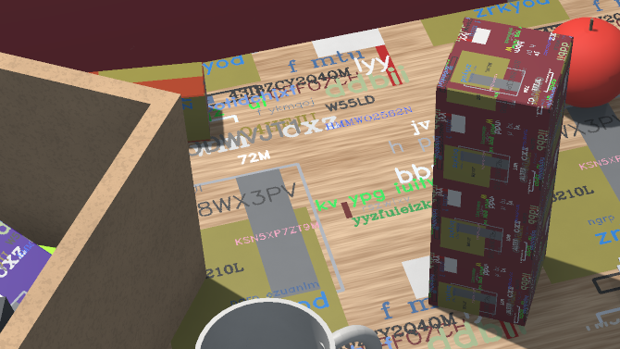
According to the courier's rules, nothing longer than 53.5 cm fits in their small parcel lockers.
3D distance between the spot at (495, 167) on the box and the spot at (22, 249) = 30.1 cm
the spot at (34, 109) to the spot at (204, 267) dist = 16.3 cm
